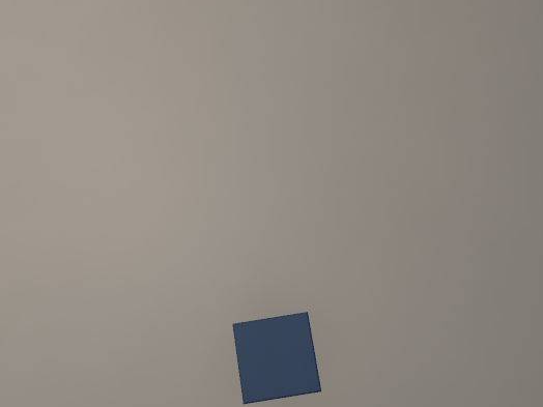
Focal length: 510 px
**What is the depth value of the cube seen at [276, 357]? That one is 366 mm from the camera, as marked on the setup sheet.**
366 mm

